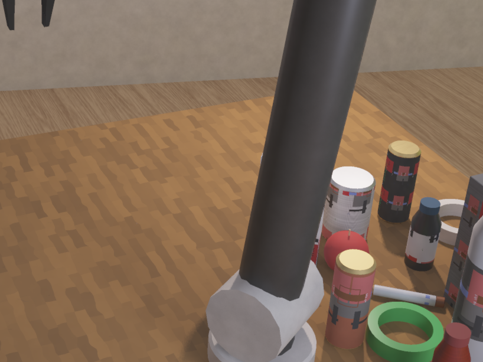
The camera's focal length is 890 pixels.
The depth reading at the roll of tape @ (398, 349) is 47 inches.
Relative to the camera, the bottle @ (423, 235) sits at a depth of 53 inches.
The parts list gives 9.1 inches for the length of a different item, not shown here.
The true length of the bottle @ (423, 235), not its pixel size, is 5 inches.
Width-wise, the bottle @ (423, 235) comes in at 2 inches.
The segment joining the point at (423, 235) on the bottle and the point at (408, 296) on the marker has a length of 4 inches.
